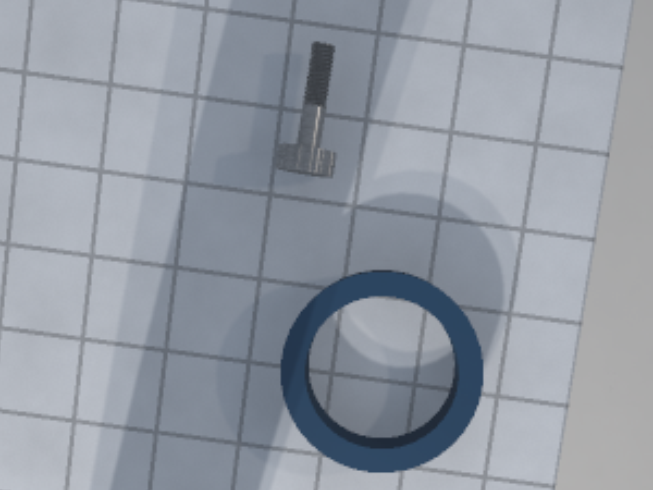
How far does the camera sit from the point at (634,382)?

130.5 centimeters.

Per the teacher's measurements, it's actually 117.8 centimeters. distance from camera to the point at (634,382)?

117.8 centimeters.

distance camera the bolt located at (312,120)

38.1 centimeters.

